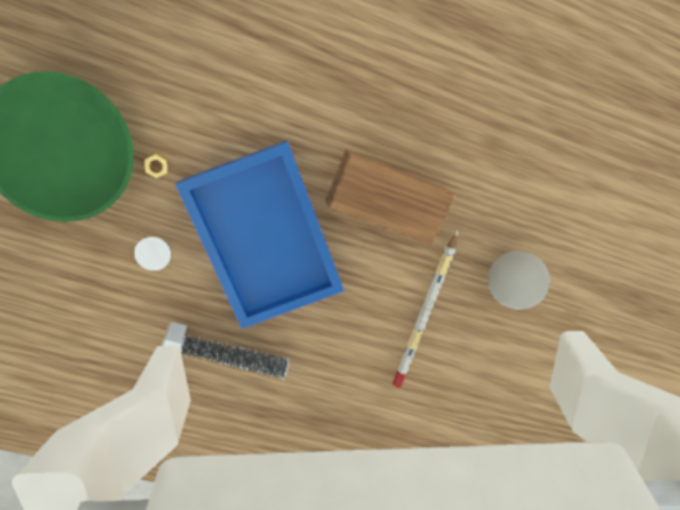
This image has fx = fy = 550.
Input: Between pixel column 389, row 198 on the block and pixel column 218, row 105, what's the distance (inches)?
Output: 4.7
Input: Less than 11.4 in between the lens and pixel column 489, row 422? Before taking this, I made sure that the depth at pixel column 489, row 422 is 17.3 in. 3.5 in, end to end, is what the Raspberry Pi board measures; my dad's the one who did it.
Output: no
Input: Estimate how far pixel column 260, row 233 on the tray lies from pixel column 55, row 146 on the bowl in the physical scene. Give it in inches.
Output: 5.3
